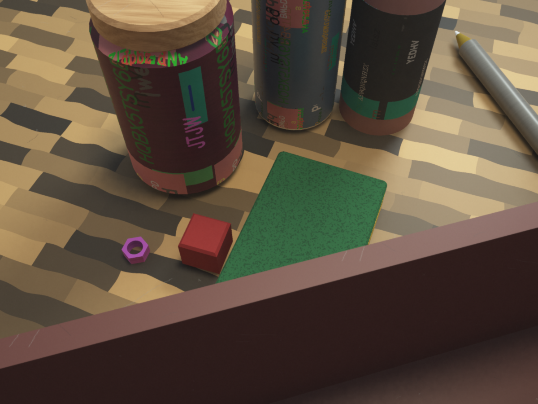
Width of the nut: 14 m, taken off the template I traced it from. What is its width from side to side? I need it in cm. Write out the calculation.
14 m can't be right, so I'll go by the picture.
Depth: about 32.3 cm
Edges: (123, 252), (149, 248)
Apparent size = sqrt((149 - 123)^2 + (252 - 248)^2) = 26 px
Focal length: about 580 px
Actual size = depth * apparent size / focal length = 32.3 * 26 / 580 = 1.4 cm
